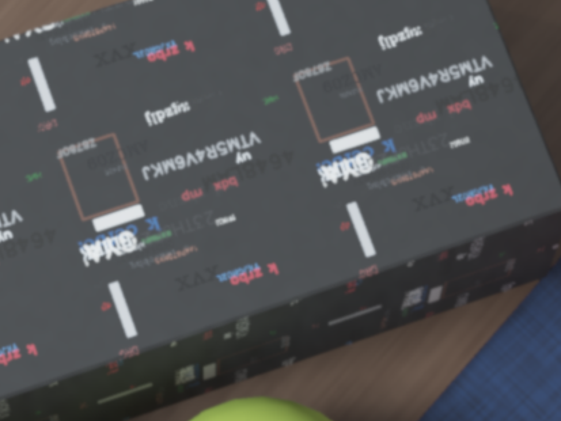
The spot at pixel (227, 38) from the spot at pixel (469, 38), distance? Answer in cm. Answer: about 6.2 cm
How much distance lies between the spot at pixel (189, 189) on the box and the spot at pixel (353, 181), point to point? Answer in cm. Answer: about 4.1 cm
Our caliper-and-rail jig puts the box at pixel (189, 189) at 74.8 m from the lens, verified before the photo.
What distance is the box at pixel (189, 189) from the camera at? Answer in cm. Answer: About 74.8 cm, going by the photo. Is 74.8 m a typo?
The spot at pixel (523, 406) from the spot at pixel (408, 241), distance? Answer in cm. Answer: about 7.7 cm
